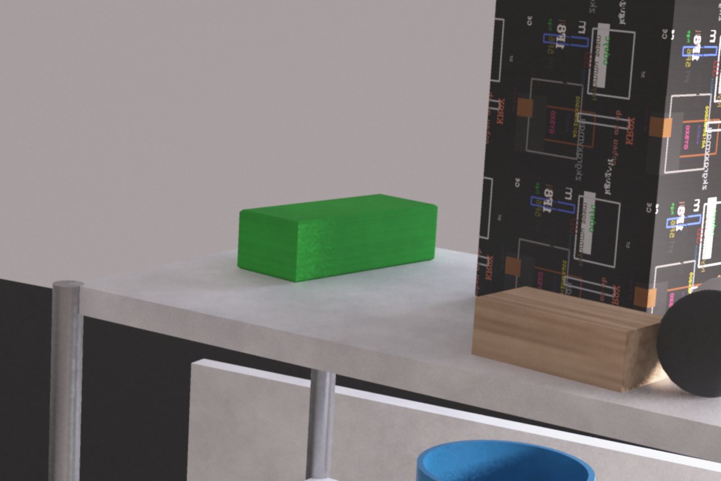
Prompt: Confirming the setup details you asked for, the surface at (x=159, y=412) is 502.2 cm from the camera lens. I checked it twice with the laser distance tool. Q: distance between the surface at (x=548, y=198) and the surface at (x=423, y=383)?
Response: 13.5 cm.

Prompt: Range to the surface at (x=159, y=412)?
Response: 502.2 cm.

